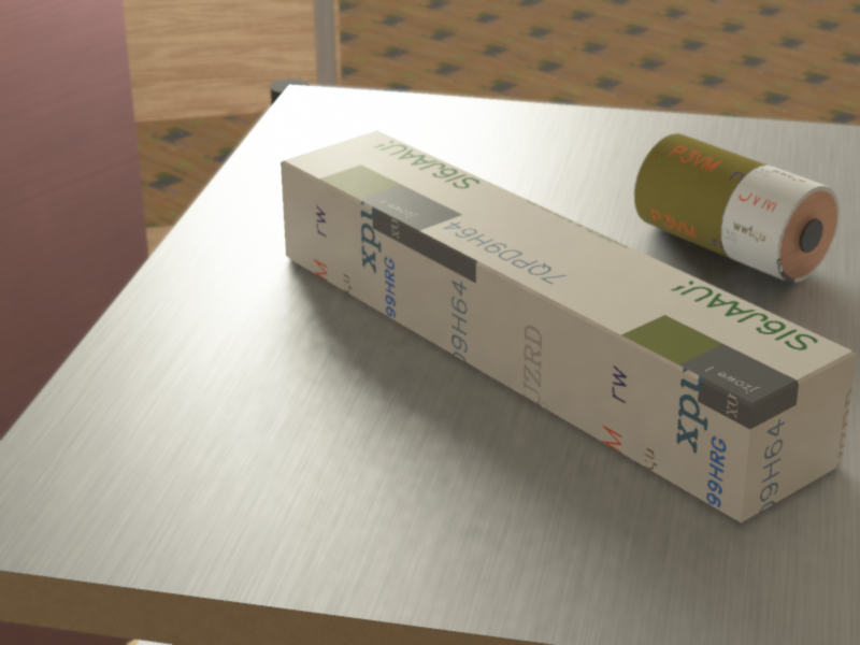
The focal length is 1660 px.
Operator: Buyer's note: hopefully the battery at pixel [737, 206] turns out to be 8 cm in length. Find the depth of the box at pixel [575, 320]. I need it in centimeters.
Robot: 45 cm or so.
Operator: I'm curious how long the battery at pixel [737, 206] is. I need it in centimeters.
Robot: I'd say 7 cm.
